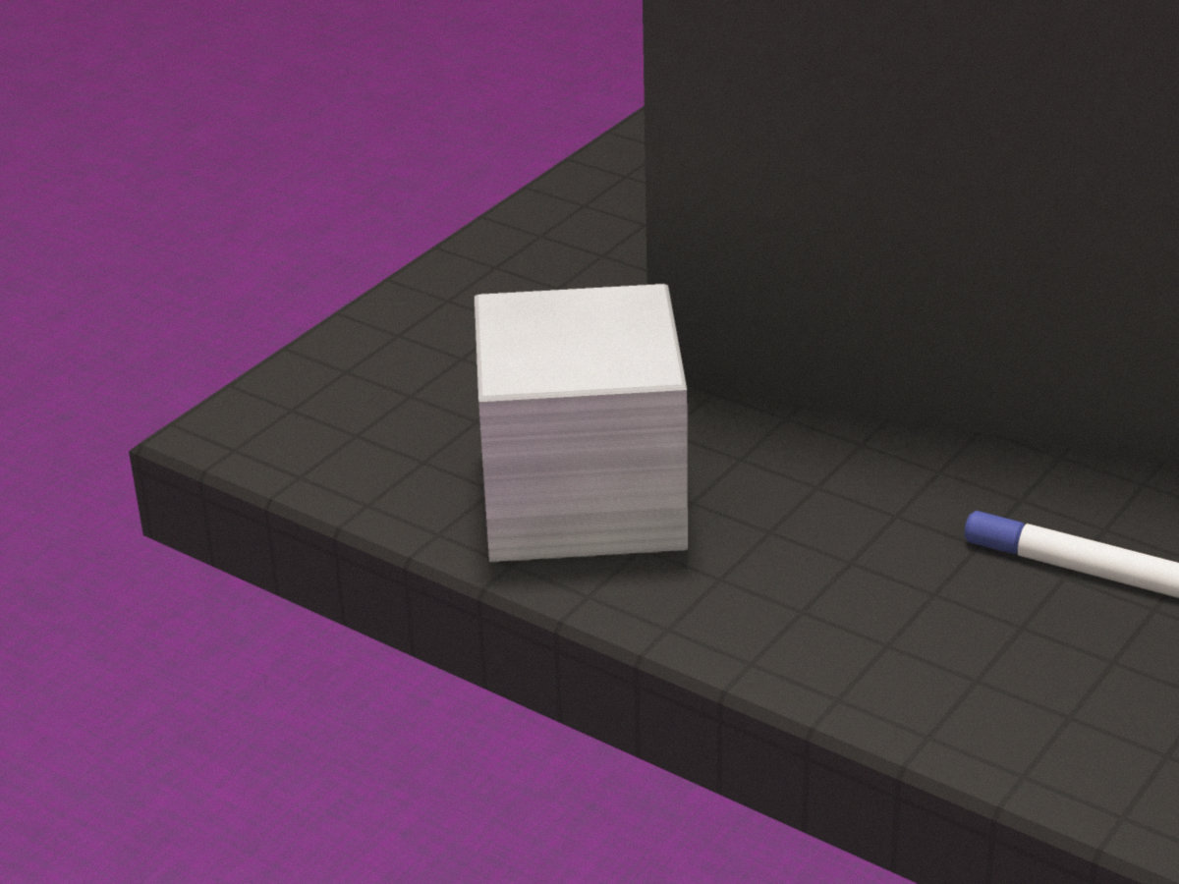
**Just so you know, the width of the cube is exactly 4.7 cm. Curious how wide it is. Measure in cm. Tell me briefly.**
I'll go with the given 4.7 cm.

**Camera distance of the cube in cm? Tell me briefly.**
52 cm from the camera.

